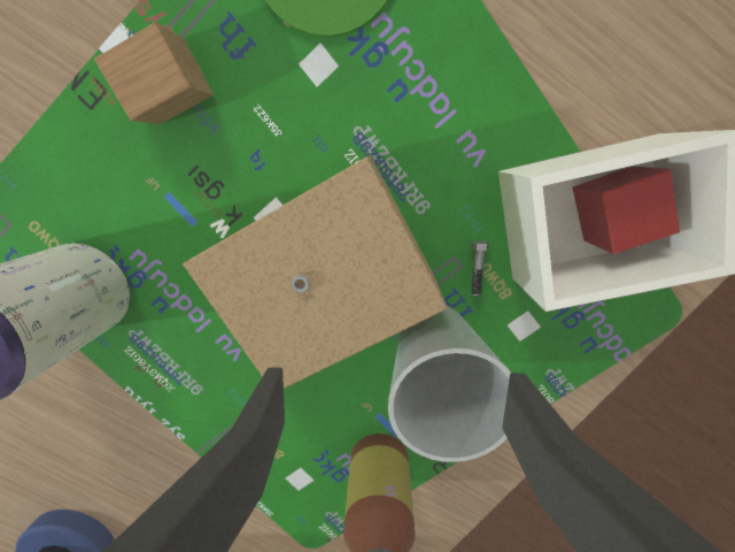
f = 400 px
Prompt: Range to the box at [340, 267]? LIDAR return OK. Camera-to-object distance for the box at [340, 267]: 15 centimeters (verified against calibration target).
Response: 15 centimeters

